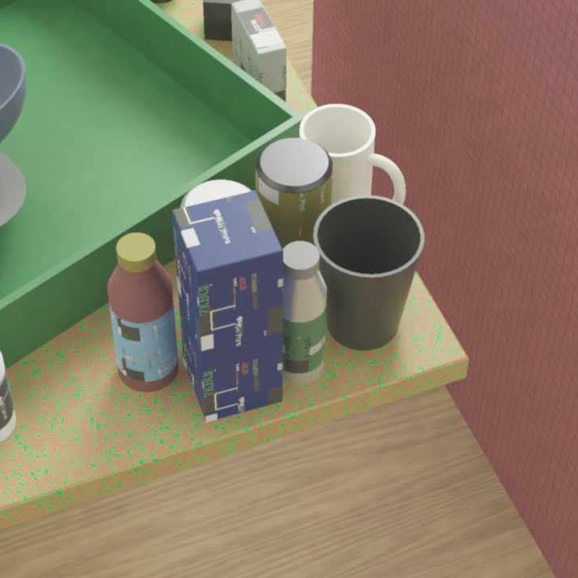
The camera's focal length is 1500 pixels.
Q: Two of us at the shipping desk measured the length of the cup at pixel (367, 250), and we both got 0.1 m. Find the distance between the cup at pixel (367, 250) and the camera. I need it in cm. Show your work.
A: Actual size ~ 10.0 cm (your figure)
Endpoints: (337, 341), (380, 196)
Size in pixels = sqrt((380 - 337)**2 + (341 - 196)**2) = 151 px
Distance from the camera = focal length * actual size / size in pixels = 1500 * 10.0 / 151 = 99.3 cm
